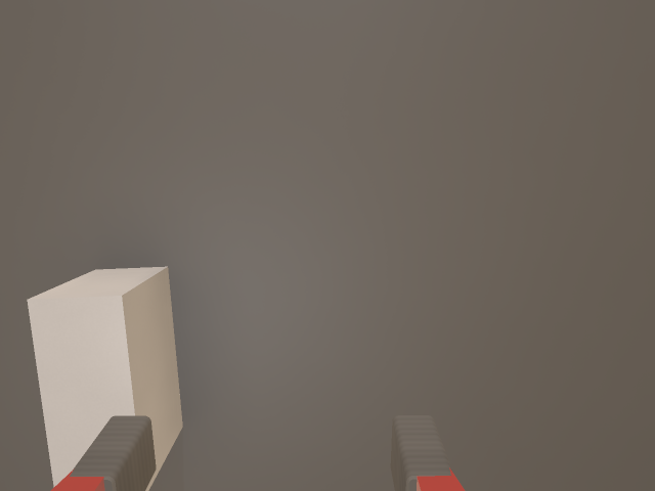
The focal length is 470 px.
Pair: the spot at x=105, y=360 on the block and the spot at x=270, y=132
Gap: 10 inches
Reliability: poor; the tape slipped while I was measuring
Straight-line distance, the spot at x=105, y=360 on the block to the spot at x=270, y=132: 5 inches.
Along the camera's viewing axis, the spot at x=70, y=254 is 9 inches out.
